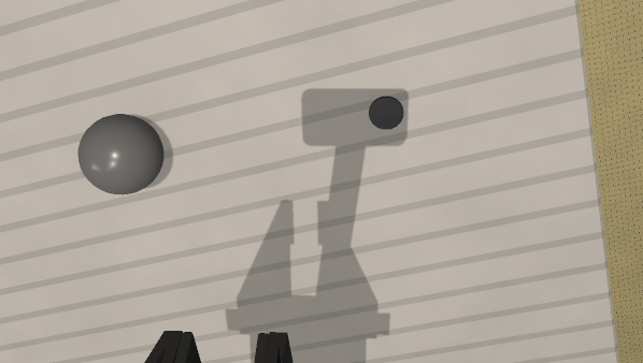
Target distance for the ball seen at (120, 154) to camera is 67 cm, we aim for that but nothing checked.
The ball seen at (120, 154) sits 29.7 cm from the camera.
